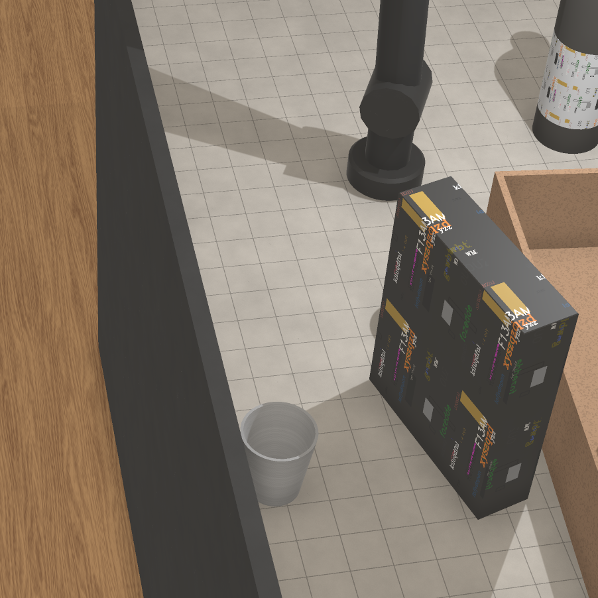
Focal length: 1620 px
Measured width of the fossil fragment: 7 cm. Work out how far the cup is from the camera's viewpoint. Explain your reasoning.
Physical span ≈ 7.1 cm
Edges: (248, 460), (315, 443)
Span in the image = √((315 − 248)² + (460 − 443)²) = 69 px
Depth = focal length × physical span / span in the image = 1620 × 7.1 / 69 = 166.7 cm
